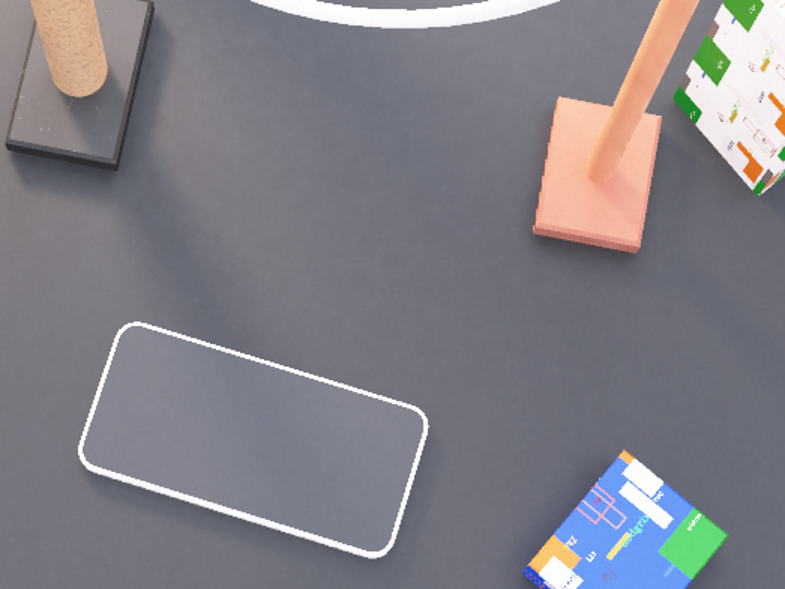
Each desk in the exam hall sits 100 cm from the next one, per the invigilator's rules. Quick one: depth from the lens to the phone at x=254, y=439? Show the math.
True span ≈ 7.5 cm
Edges: (230, 514), (276, 364)
Apparent span = √((276 - 230)² + (514 - 364)²) = 157 px
Focal length ≈ 2190 px
Distance from the camera = focal length × true span / apparent span = 2190 × 7.5 / 157 = 104.6 cm
